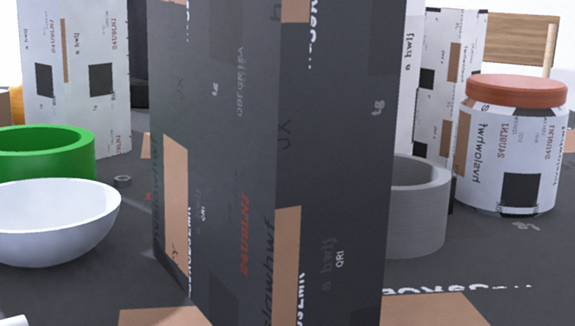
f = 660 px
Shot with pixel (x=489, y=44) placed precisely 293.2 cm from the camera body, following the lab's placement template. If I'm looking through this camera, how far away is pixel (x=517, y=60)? 290 cm.
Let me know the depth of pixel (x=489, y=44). 293.2 cm.
